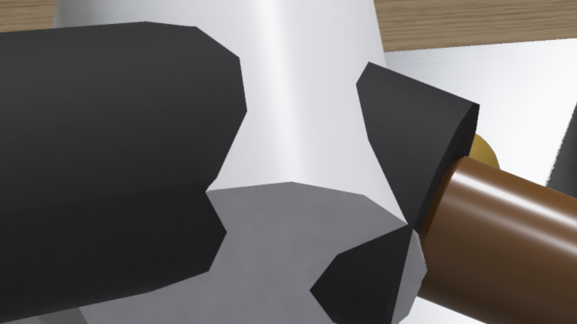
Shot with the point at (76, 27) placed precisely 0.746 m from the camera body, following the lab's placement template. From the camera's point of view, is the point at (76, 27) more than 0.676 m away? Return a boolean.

True

